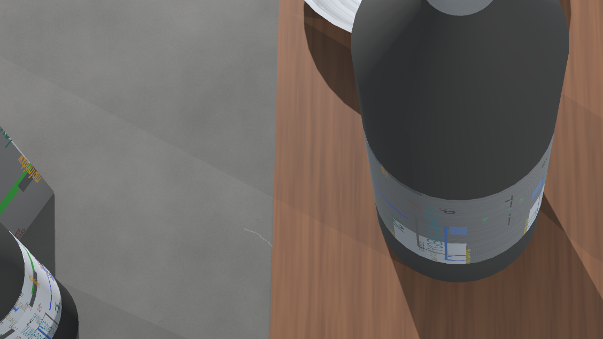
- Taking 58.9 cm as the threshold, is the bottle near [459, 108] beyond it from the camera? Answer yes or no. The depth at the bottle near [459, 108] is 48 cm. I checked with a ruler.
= No
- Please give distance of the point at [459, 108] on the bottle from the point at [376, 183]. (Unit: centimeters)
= 11.7
